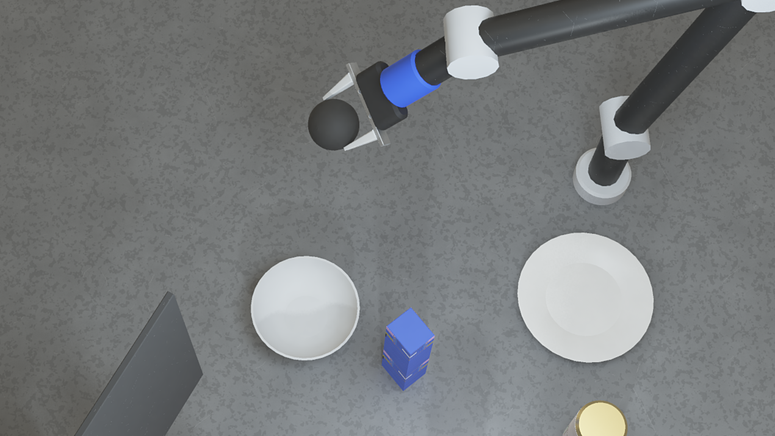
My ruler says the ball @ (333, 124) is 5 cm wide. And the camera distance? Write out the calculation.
Actual size = 5.0 cm (from the question)
Endpoints: (308, 124), (359, 124)
Apparent size = 359 − 308 = 51 px
Focal length ≈ 1330 px
Depth = focal length × actual size / apparent size = 1330 × 5.0 / 51 = 130.4 cm
